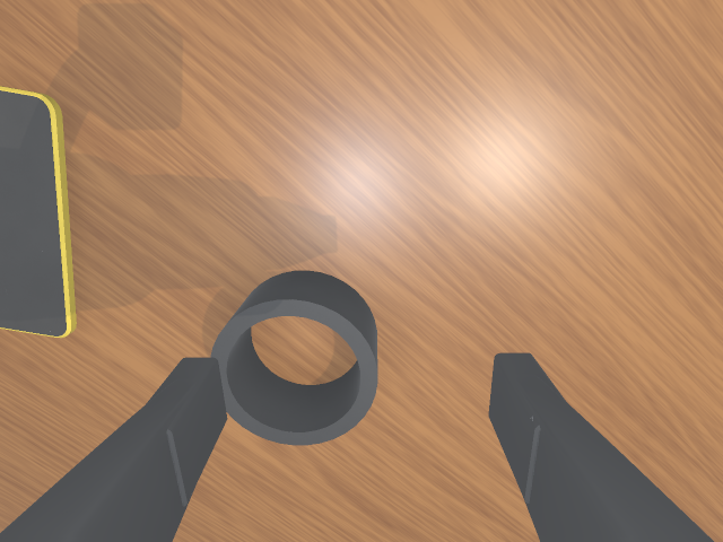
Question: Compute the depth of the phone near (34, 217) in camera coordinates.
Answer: 24 centimetres

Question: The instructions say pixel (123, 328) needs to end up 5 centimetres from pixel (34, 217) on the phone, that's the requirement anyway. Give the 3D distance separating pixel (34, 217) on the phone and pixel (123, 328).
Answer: 9 centimetres

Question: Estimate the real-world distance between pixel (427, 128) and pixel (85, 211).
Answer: 21 centimetres

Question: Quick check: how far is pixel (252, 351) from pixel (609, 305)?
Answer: 24 centimetres

